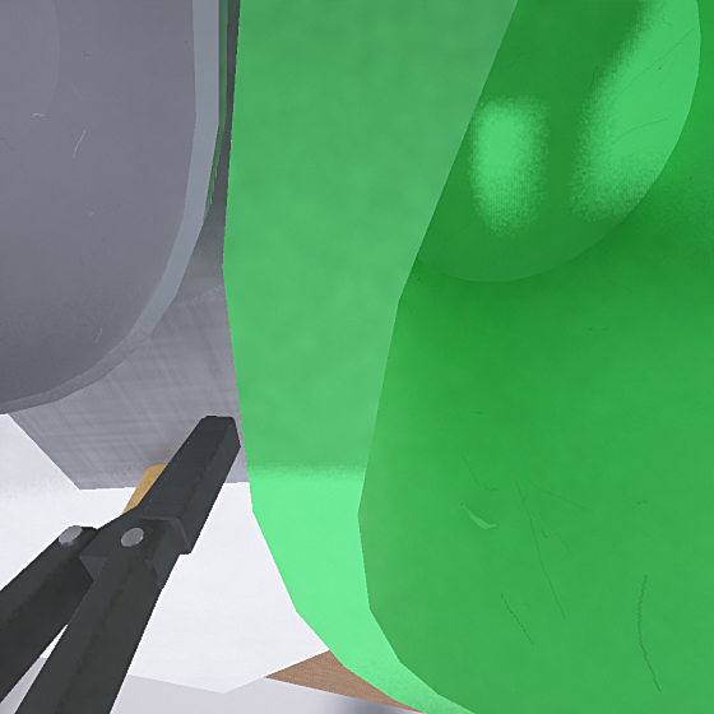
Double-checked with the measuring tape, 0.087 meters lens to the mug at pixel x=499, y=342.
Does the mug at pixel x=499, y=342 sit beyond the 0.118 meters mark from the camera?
no
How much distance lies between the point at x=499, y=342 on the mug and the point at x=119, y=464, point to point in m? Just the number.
0.19
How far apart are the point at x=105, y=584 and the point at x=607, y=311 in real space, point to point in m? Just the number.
0.128
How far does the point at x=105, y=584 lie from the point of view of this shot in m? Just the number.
0.075
